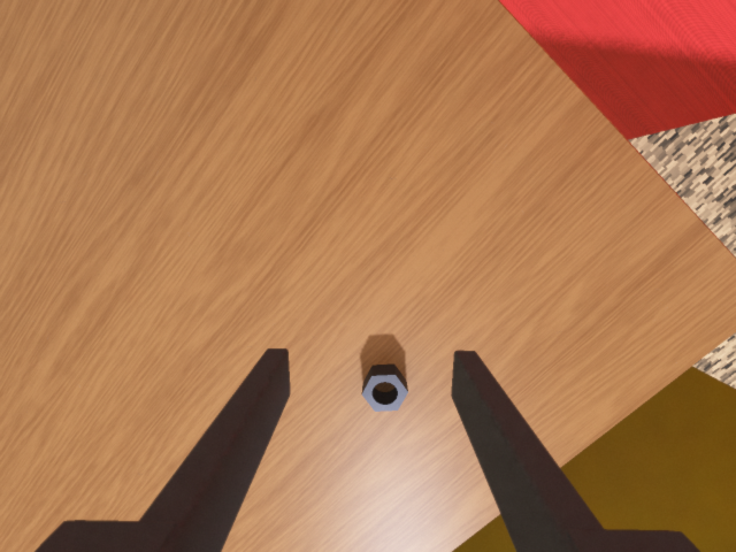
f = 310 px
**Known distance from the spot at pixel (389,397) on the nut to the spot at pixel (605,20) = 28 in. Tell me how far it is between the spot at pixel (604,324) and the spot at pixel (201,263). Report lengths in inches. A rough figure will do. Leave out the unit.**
15

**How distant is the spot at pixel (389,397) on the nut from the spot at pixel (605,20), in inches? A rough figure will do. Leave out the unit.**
28

